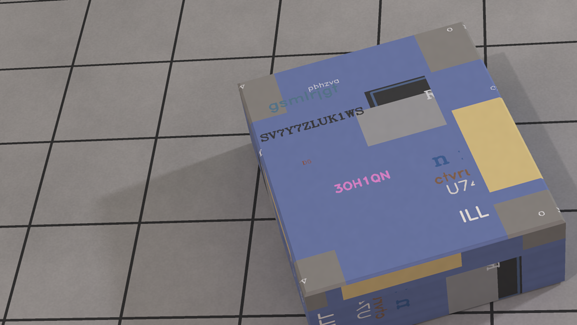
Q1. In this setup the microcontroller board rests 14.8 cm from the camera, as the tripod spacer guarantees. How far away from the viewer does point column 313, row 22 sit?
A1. roughly 46.6 cm

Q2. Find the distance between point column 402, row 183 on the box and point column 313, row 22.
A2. roughly 11 cm

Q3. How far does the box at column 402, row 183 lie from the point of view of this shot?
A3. roughly 37.3 cm

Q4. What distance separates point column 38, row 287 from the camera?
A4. roughly 40.4 cm

